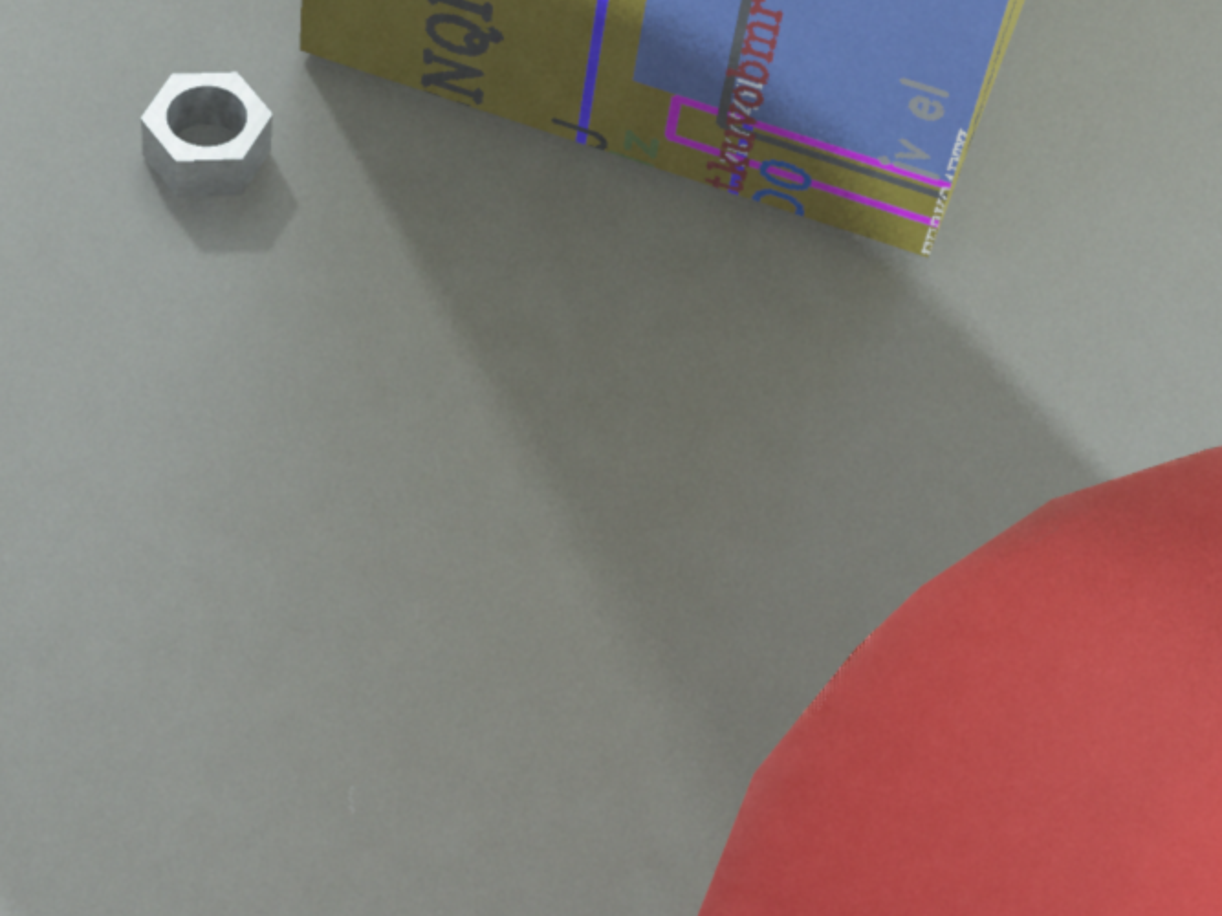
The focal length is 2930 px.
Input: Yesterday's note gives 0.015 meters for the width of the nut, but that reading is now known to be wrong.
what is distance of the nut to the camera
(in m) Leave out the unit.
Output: 0.253
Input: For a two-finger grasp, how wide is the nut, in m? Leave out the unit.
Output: 0.011
